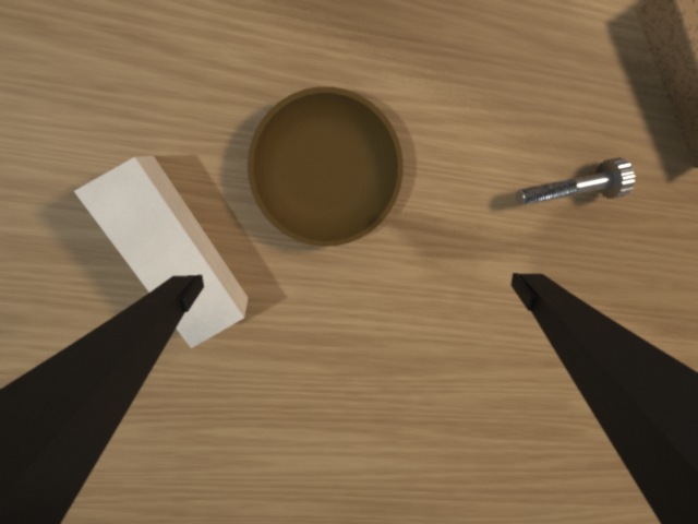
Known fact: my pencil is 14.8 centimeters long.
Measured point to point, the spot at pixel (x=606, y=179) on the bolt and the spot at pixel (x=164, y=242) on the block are 25.2 centimeters apart.
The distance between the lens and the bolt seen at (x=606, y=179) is 26.1 centimeters.
